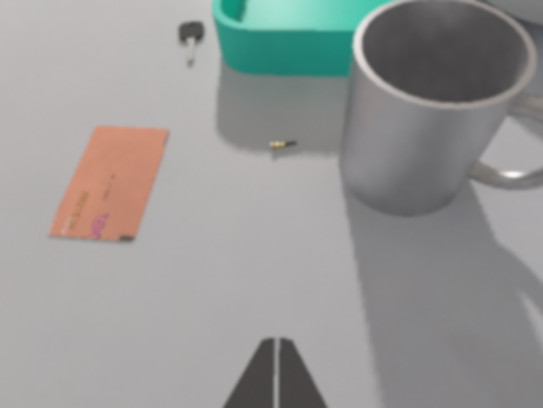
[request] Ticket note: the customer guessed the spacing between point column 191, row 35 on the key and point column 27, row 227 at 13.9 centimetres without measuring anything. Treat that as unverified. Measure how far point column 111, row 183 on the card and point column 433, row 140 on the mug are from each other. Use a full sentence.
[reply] Measured point to point, point column 111, row 183 on the card and point column 433, row 140 on the mug are 18.8 centimetres apart.
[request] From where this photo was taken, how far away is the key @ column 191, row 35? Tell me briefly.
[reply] The depth of the key @ column 191, row 35 is 31.5 centimetres.
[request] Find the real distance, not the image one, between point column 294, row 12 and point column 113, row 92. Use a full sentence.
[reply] The direct distance between point column 294, row 12 and point column 113, row 92 works out to 15.8 centimetres.
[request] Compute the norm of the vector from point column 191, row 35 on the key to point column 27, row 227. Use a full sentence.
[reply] Going straight from point column 191, row 35 on the key to point column 27, row 227 covers 18.9 centimetres.
